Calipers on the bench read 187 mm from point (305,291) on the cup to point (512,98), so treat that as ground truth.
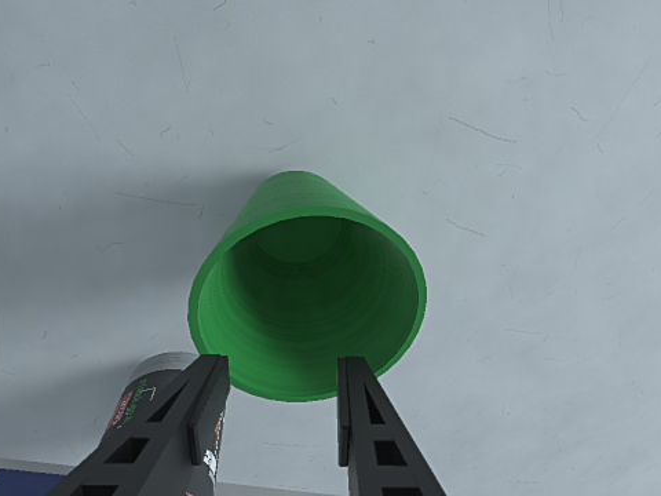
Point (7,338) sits 252 mm from the camera.
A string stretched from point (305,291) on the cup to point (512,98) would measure 187 mm.
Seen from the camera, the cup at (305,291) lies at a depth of 228 mm.
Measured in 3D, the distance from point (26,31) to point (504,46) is 263 mm.
